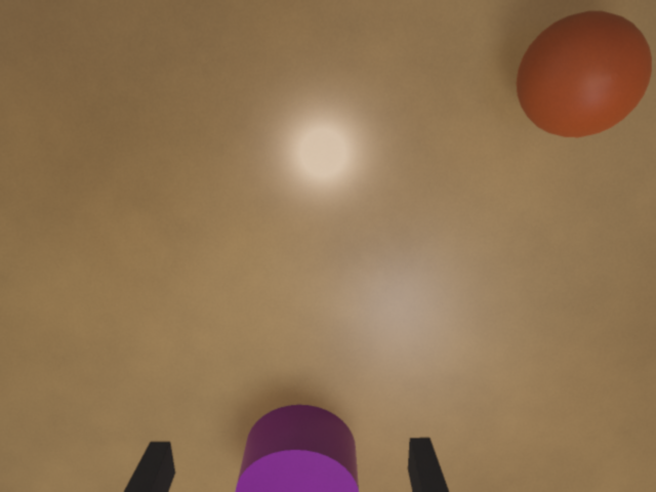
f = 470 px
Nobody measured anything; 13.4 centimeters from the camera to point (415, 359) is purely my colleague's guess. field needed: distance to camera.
18.9 centimeters
